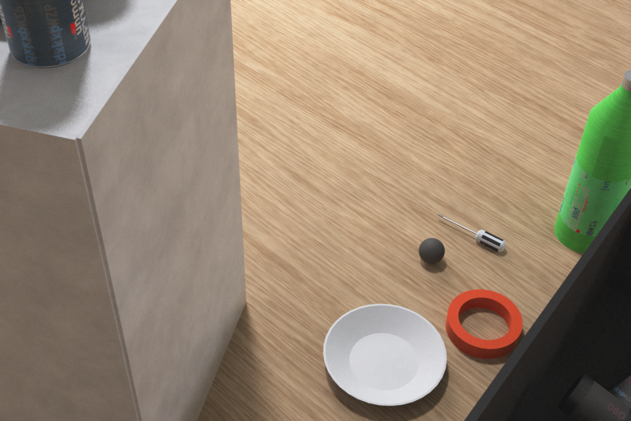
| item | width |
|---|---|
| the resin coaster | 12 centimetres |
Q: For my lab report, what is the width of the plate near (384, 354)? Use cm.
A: The span of the plate near (384, 354) from edge to edge is 17 centimetres.
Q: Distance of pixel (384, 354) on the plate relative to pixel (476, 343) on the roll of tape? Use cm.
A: Going straight from pixel (476, 343) on the roll of tape to pixel (384, 354) on the plate covers 13 centimetres.
